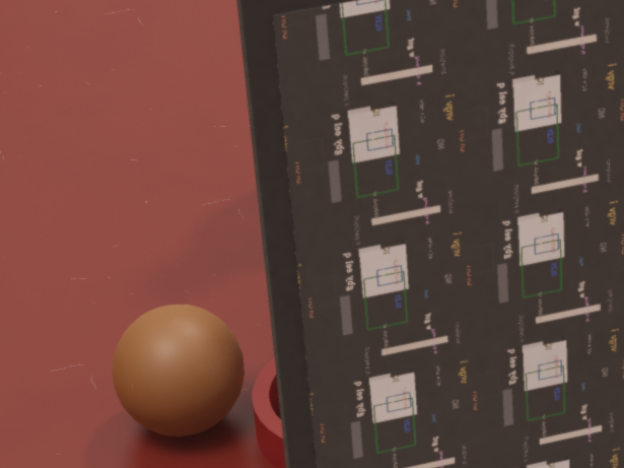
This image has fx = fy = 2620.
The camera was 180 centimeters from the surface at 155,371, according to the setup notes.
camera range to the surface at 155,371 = 180 centimeters
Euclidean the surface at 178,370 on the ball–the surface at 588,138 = 71 centimeters
